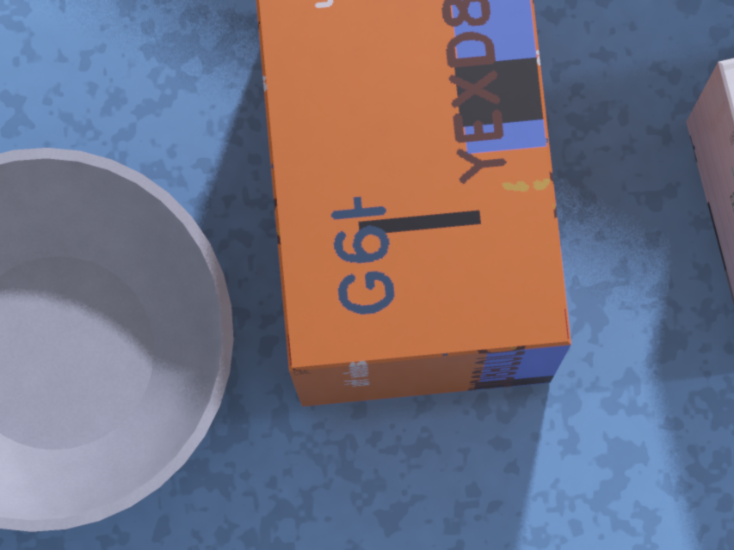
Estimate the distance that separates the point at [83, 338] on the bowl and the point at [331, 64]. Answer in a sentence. The straight-line distance between the point at [83, 338] on the bowl and the point at [331, 64] is 12cm.
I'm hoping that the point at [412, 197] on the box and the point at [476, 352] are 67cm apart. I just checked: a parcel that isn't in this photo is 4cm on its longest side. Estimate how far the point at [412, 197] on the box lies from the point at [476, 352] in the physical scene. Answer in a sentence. A string stretched from the point at [412, 197] on the box to the point at [476, 352] would measure 4cm.
